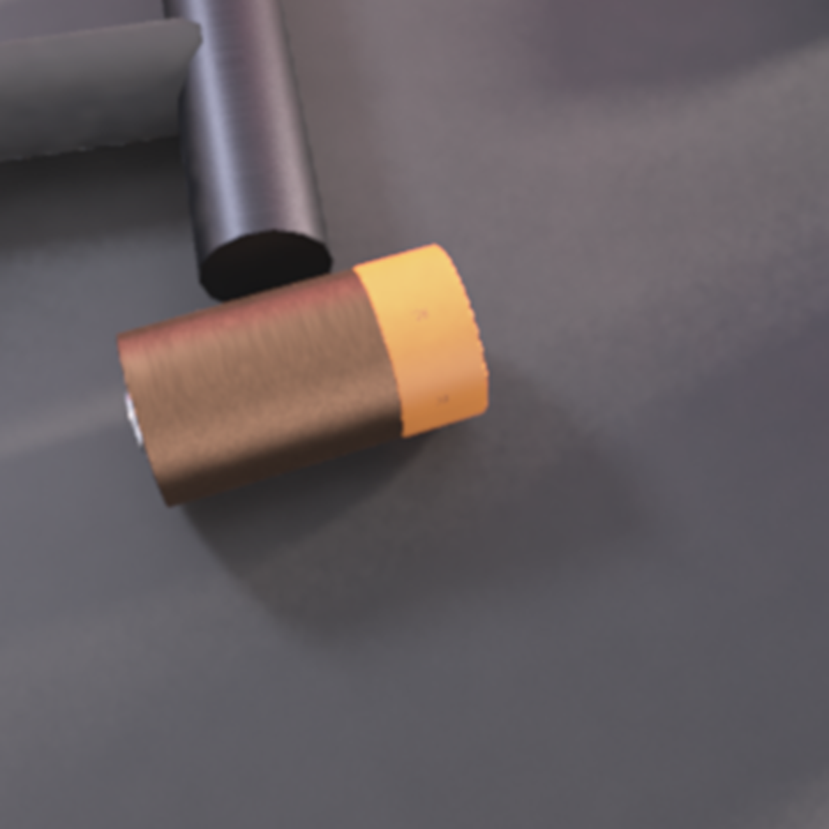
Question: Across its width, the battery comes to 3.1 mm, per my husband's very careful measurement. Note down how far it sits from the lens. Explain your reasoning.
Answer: 3.1 mm can't be right, so I'll go by the picture.
Real size ≈ 3.1 cm
Endpoints: (278, 290), (328, 458)
Apparent size = √((328 - 278)² + (458 - 290)²) = 175 px
Focal length ≈ 1270 px
Distance from the camera = focal length · real size / apparent size = 1270 · 3.1 / 175 = 22.5 cm
